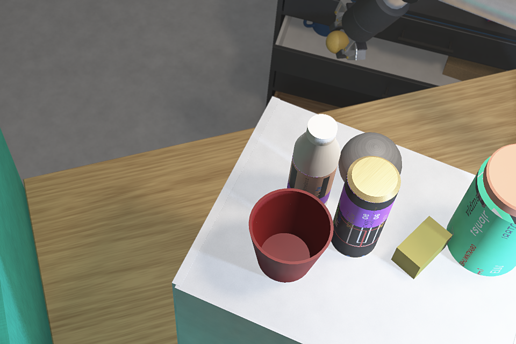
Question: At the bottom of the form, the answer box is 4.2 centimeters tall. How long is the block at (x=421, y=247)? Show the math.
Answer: Distance ≈ 85.2 cm
Edges: (400, 268), (442, 226)
Span in the image = sqrt((442 - 400)^2 + (268 - 226)^2) = 59 px
Focal length ≈ 780 px
Actual span = distance * span in the image / focal length = 85.2 * 59 / 780 = 6.4 cm
